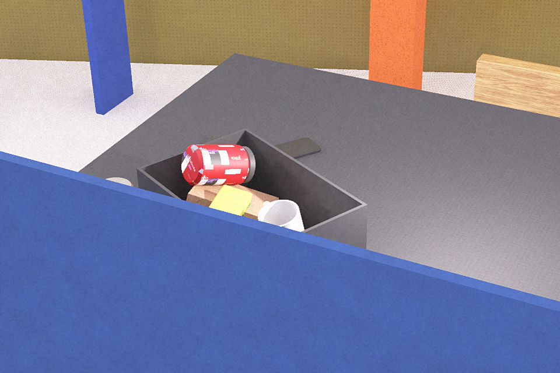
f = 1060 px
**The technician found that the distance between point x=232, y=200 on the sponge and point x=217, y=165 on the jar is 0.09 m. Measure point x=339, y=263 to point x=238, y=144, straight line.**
0.82 m

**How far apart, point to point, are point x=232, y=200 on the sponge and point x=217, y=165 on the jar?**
0.09 m

